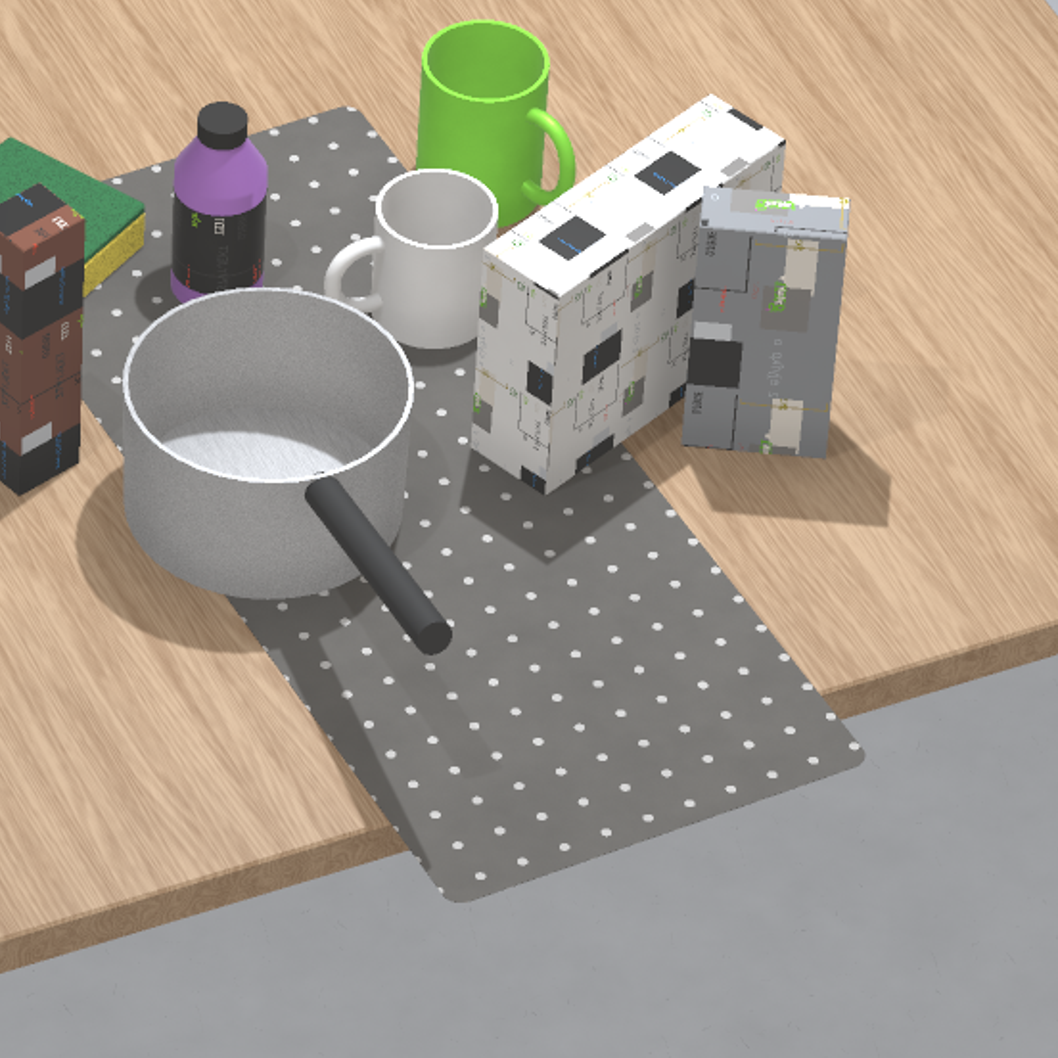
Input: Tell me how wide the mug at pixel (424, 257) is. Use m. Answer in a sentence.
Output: Measured across, the mug at pixel (424, 257) comes to 0.08 meters.
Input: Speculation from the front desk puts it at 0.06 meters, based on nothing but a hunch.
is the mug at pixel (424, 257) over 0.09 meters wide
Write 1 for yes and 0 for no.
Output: 0
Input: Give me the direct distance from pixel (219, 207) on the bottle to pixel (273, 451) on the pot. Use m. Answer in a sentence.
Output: The Euclidean distance from pixel (219, 207) on the bottle to pixel (273, 451) on the pot measures 0.15 meters.
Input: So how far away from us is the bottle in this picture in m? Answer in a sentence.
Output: The camera sees the bottle at a depth of 5.32 meters.
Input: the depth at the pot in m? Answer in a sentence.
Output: The pot sits 5.28 meters from the camera.
